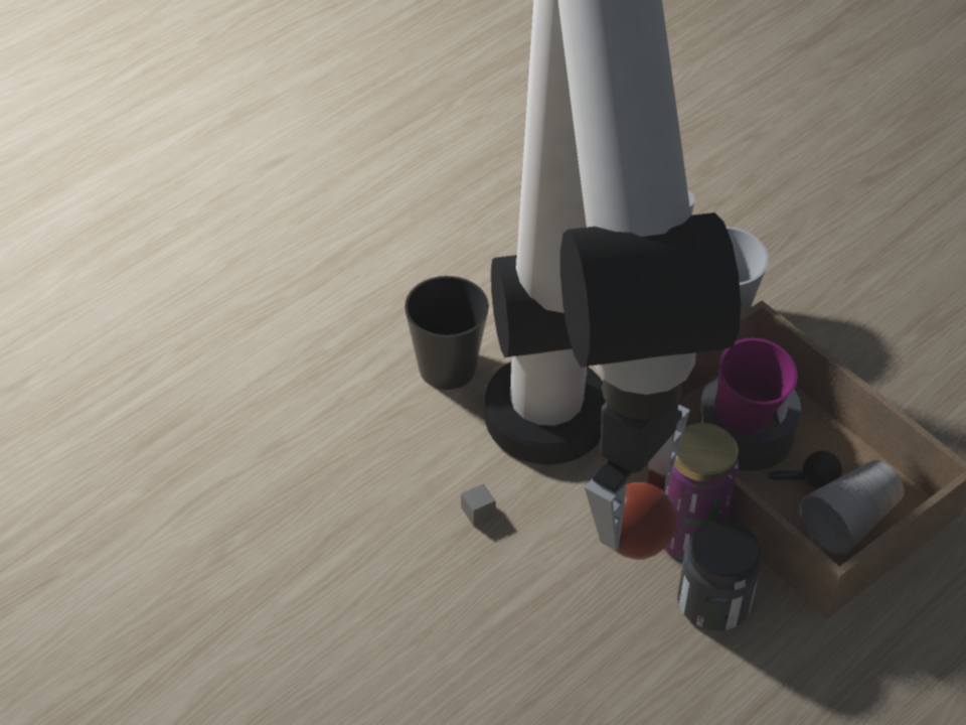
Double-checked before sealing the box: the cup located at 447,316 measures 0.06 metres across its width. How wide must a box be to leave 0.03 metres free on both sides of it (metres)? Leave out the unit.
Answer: 0.12
